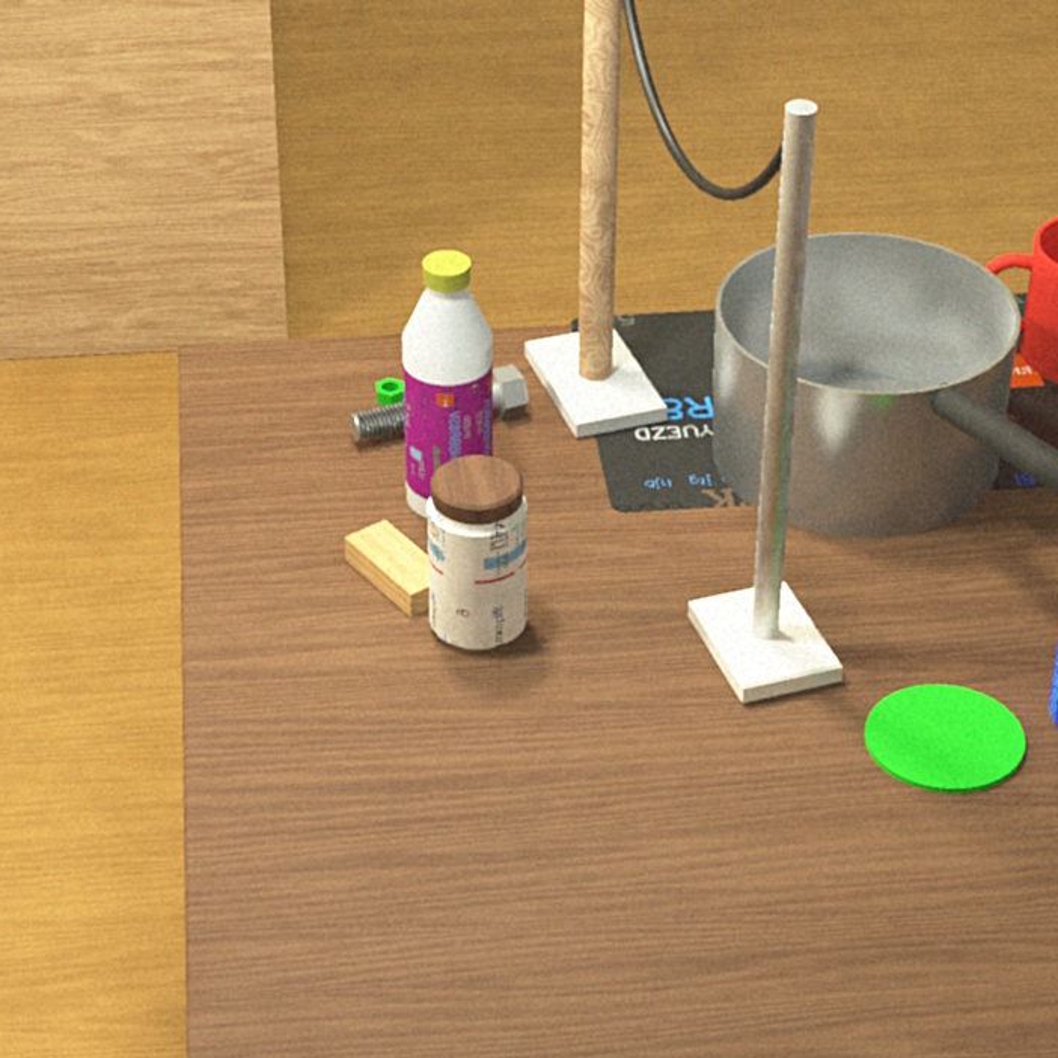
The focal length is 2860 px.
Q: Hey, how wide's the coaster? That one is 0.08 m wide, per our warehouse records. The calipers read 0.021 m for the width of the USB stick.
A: 0.08 m
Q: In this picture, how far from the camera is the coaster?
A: 1.44 m
